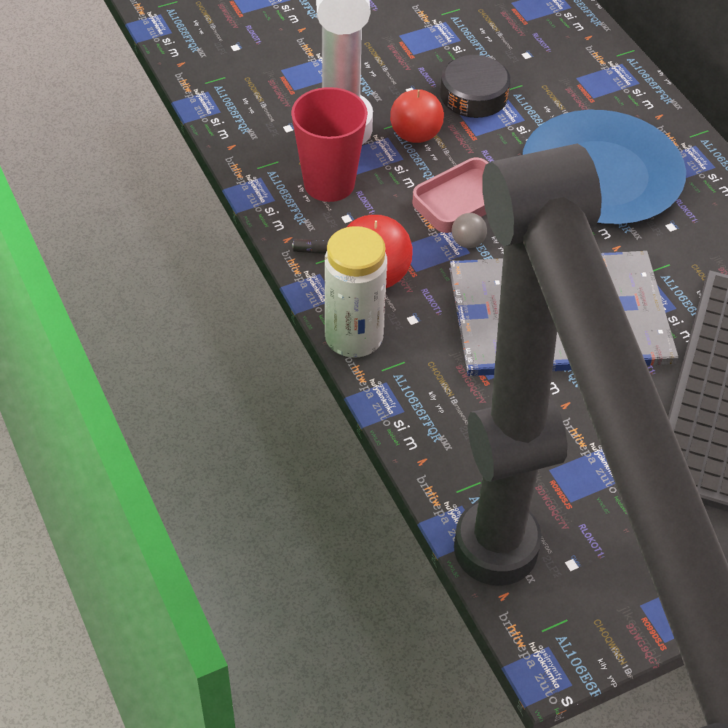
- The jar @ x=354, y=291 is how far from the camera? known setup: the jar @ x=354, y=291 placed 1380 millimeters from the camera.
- 1380 millimeters
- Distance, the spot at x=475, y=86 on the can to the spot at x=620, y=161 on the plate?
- 199 millimeters
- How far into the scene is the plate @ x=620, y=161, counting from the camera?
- 1660 millimeters
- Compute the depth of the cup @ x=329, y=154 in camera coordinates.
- 1541 millimeters
